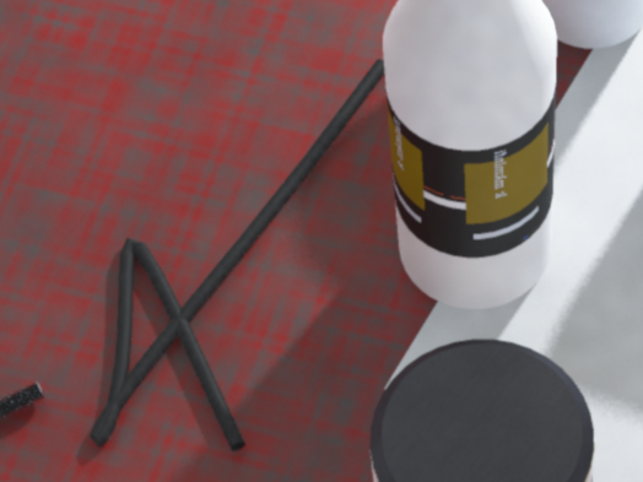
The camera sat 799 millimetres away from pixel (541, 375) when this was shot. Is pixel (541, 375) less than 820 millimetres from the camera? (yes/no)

yes

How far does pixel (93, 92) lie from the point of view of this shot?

The depth is 994 millimetres.

